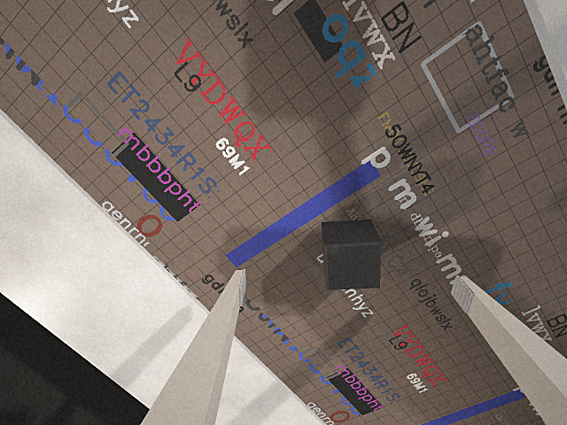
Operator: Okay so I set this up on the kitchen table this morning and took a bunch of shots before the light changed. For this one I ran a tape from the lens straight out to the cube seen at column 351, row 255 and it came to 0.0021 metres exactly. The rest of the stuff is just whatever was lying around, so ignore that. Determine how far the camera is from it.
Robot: It looks closer to 0.153 metres, so I'd double-check that 0.0021 metres.
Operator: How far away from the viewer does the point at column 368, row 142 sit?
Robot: The point at column 368, row 142 sits about 0.157 metres away.
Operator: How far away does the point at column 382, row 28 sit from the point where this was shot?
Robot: 0.137 metres or so.
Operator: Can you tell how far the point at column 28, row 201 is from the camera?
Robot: Maybe 0.184 metres.
